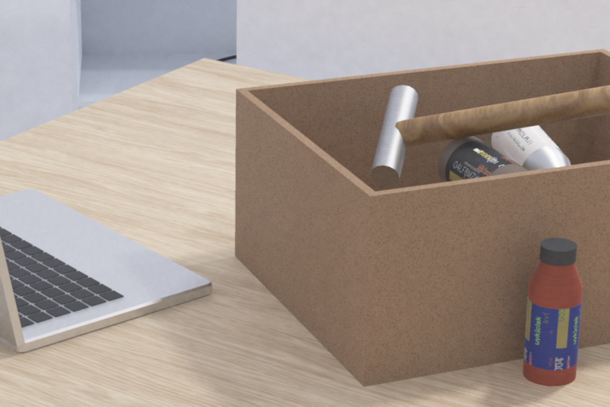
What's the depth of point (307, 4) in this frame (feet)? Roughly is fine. The depth is 8 ft.
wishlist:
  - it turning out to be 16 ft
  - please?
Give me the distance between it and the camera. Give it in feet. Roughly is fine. 8 ft or so.
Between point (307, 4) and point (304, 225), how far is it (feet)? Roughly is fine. It comes to 3 ft.
